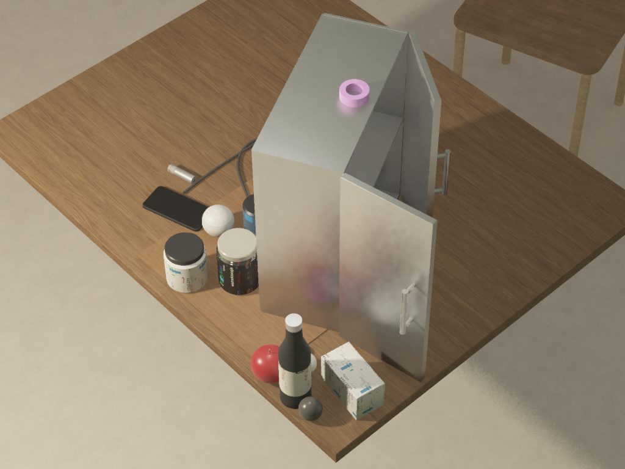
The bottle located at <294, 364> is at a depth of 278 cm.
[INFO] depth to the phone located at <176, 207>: 321 cm
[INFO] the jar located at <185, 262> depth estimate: 300 cm
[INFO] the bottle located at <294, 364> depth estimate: 278 cm
